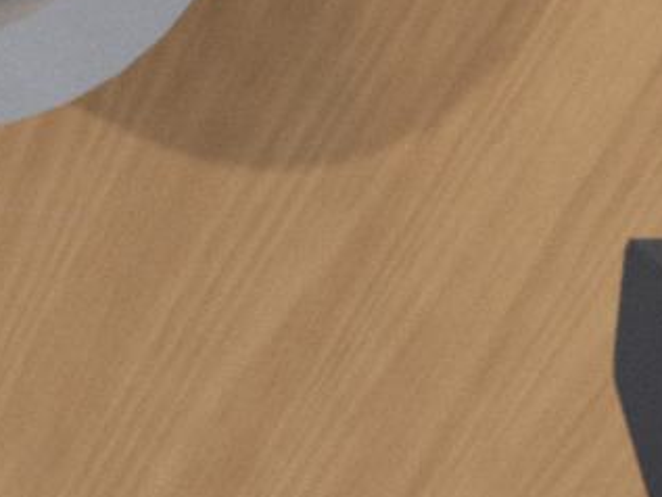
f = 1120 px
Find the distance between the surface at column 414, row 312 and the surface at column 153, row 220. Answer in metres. 0.055 metres
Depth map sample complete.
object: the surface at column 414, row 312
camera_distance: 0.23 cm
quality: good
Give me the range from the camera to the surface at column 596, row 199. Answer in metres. 0.216 metres
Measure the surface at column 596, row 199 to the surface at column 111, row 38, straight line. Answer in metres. 0.103 metres
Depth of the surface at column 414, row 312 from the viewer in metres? 0.23 cm can't be right. It looks like about 0.227 metres.
